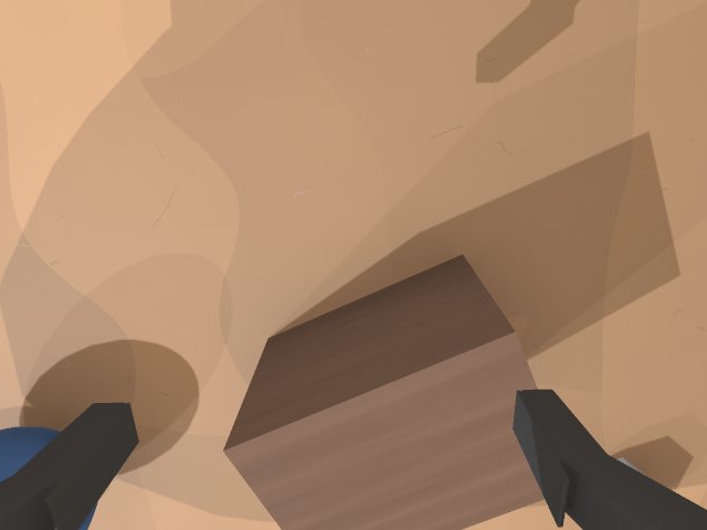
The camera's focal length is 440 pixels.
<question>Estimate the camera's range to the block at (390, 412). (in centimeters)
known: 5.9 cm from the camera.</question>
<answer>5.9</answer>
